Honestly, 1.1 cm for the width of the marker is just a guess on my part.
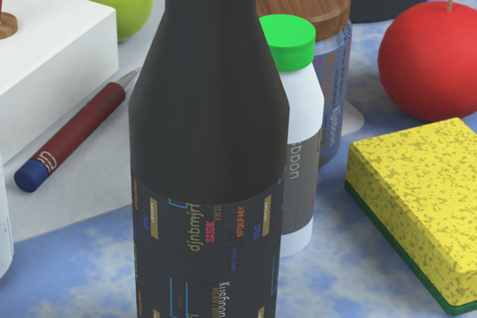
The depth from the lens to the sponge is 50.6 cm.
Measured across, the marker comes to 1.4 cm.
